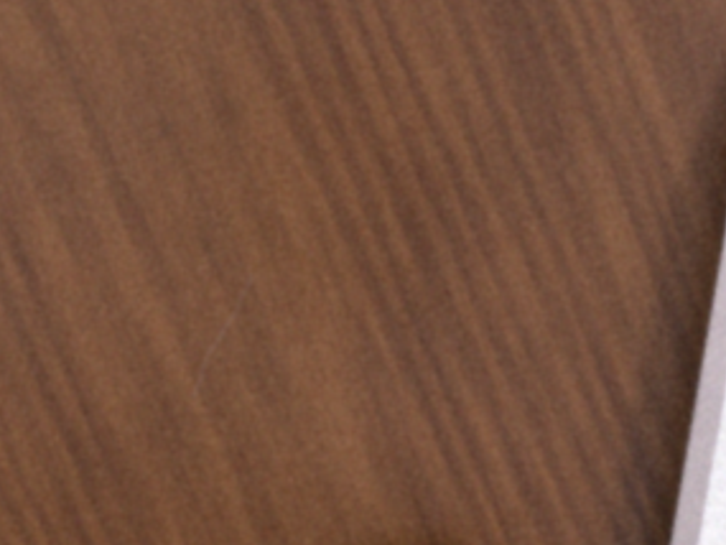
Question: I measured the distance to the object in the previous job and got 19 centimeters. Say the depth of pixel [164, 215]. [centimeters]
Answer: 12.3

